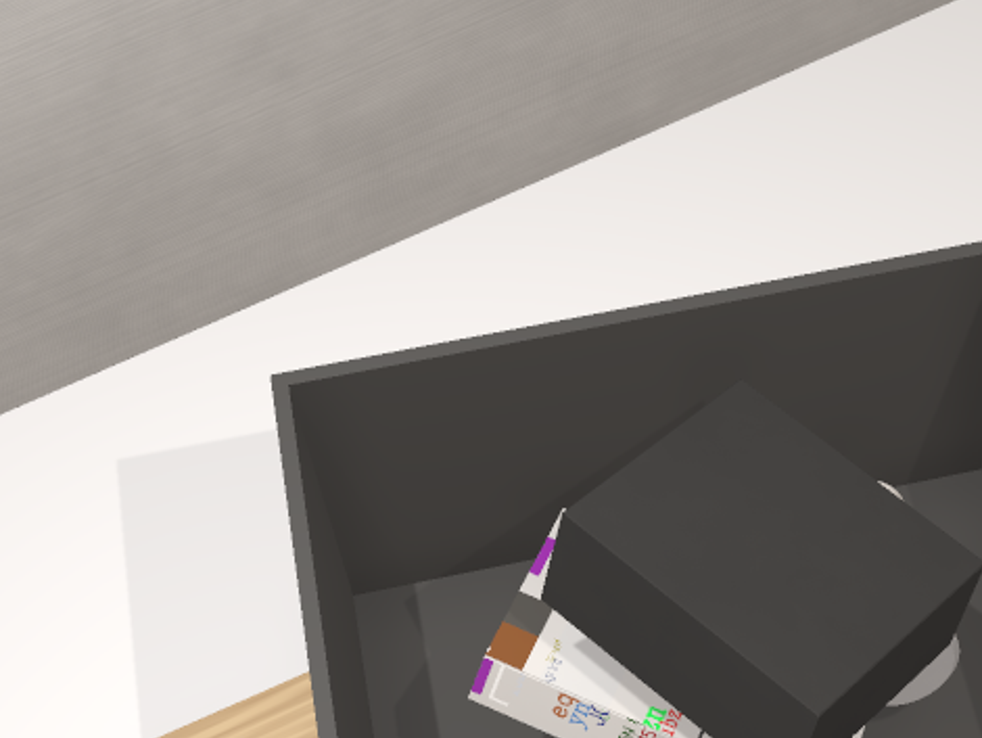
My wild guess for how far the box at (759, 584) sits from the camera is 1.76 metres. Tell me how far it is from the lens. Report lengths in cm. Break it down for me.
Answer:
Real size ≈ 18.0 cm
Opposite edges: (623, 468), (898, 690)
Apparent size = √((898 - 623)² + (690 - 468)²) = 353 px
Focal length ≈ 2540 px
Distance = focal length × real size / apparent size = 2540 × 18.0 / 353 = 129.5 cm
